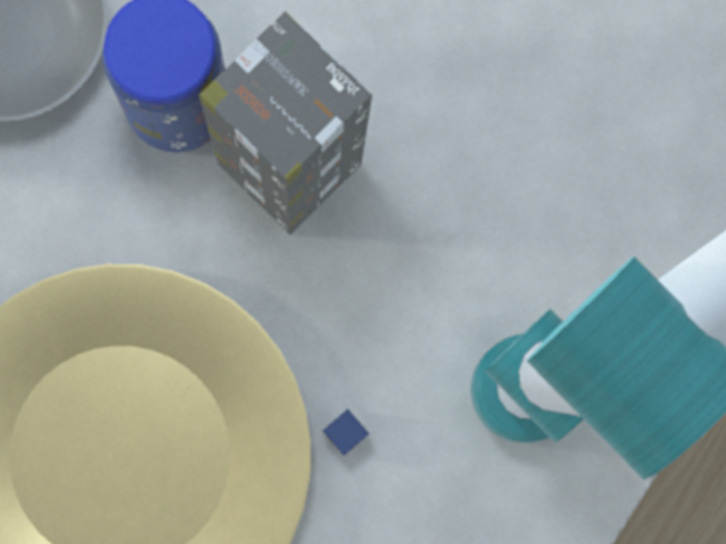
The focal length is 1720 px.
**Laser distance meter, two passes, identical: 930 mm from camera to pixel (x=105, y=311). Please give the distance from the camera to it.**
930 mm

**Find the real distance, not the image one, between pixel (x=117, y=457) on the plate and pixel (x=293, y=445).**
about 96 mm

